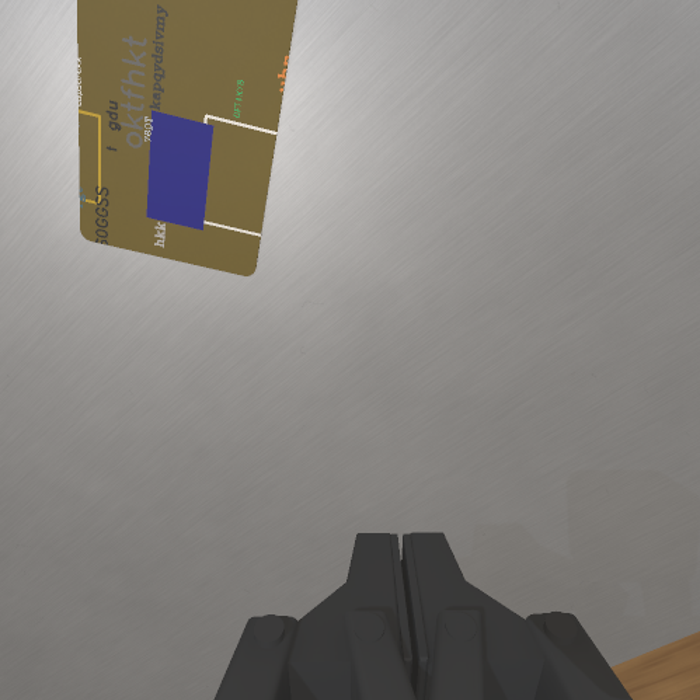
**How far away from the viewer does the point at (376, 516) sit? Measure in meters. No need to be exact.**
0.21

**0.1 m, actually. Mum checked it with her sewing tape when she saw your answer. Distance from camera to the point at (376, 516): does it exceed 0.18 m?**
no

